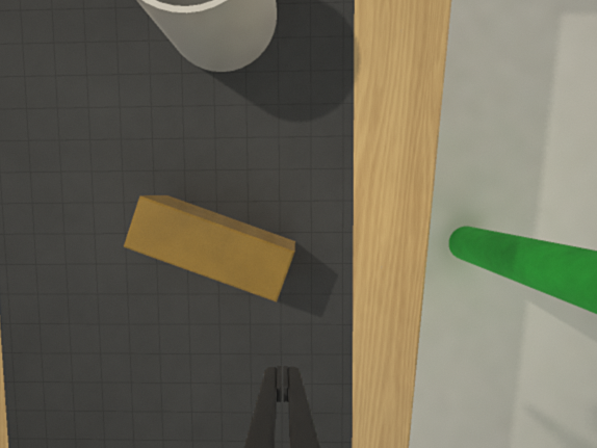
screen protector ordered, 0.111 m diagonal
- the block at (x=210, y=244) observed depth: 0.224 m.
